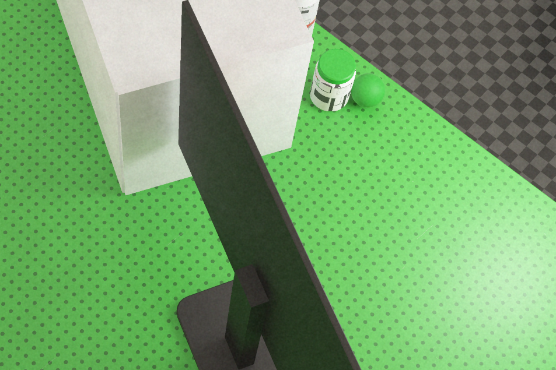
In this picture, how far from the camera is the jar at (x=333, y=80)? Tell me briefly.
1.82 m.
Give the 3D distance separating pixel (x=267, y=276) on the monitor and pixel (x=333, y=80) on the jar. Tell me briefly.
About 0.5 m, straight-line.
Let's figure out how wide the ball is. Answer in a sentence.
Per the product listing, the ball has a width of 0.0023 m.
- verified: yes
It looks closer to 0.05 m, so I'd double-check that 0.0023 m.
